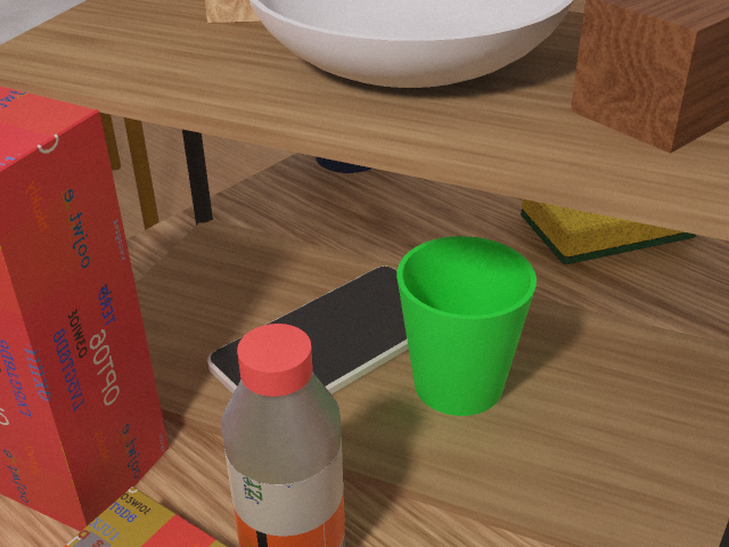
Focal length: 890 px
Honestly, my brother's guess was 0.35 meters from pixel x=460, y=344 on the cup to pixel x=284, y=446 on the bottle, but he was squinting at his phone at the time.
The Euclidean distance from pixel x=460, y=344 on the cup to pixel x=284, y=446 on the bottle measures 0.132 meters.
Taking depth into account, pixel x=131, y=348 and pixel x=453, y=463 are 0.179 meters apart.
